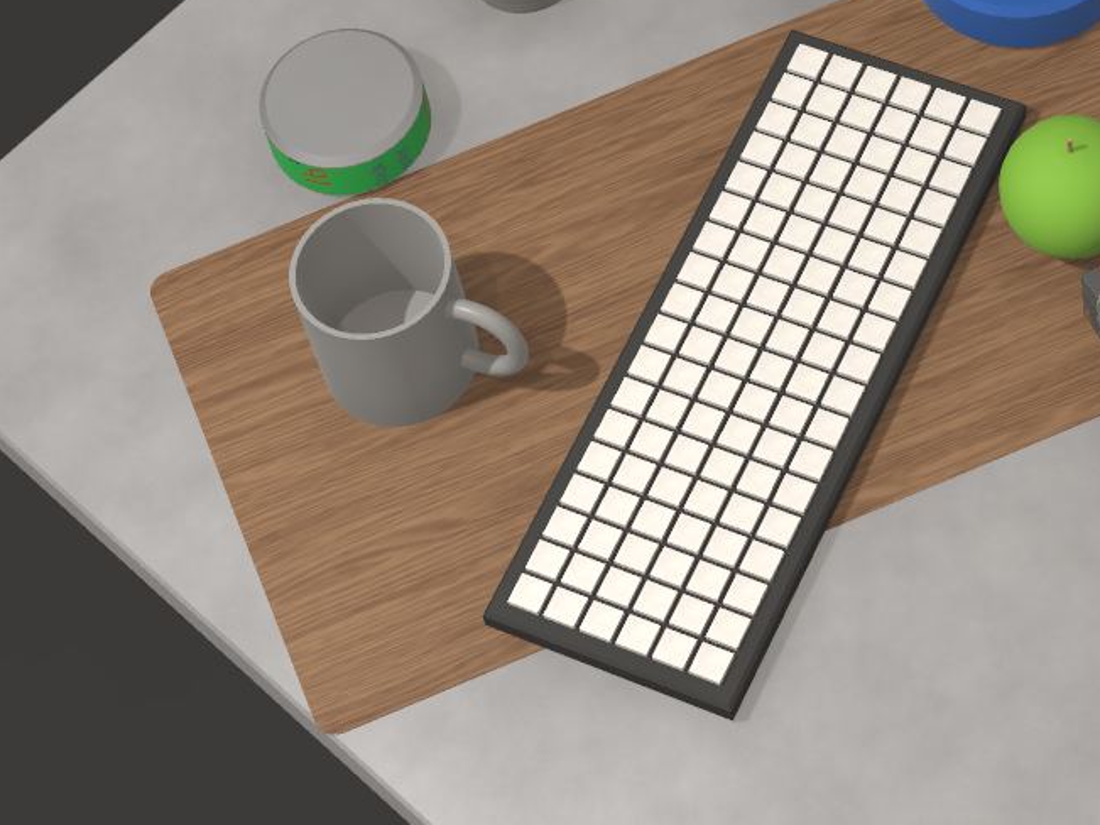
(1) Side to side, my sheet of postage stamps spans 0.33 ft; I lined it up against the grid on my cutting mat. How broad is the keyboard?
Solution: 0.4 ft
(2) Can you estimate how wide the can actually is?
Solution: 0.3 ft
